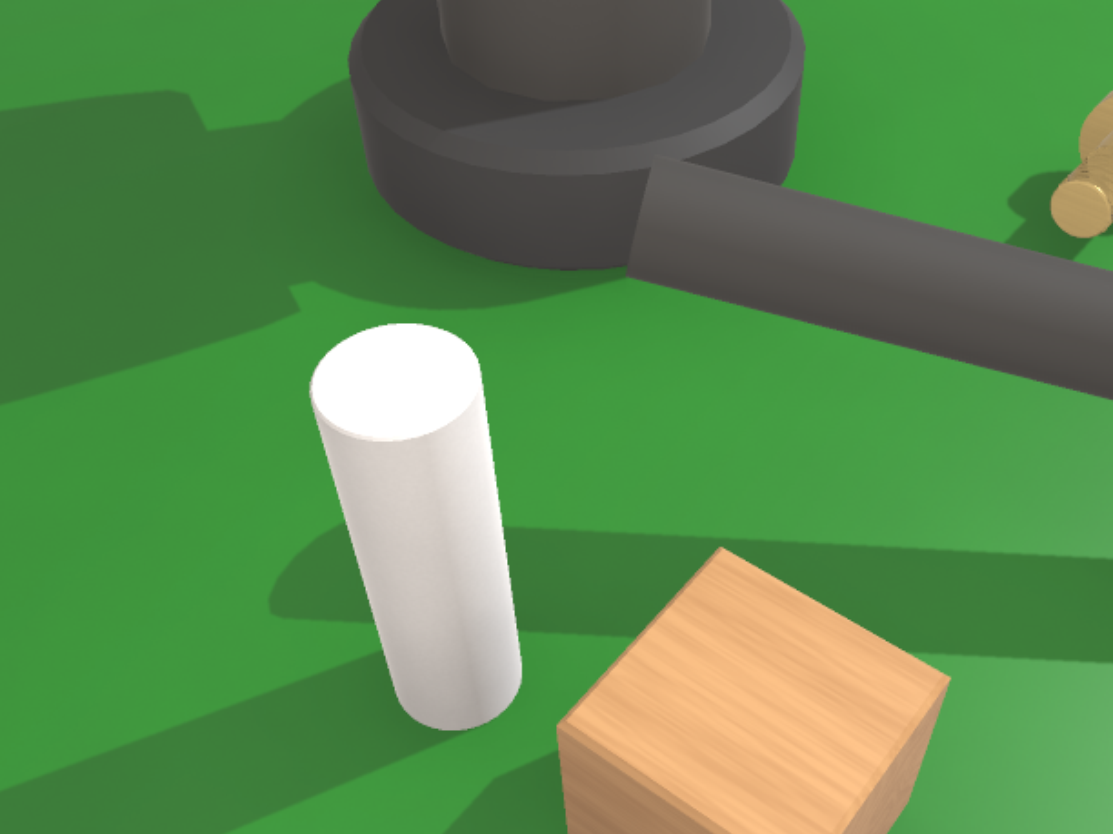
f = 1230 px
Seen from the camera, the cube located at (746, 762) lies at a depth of 17.5 cm.
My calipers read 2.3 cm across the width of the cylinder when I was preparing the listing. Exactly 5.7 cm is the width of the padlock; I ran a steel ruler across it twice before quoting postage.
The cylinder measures 2.3 cm across.
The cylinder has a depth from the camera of 17.9 cm.
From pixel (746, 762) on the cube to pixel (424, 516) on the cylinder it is 5.8 cm.
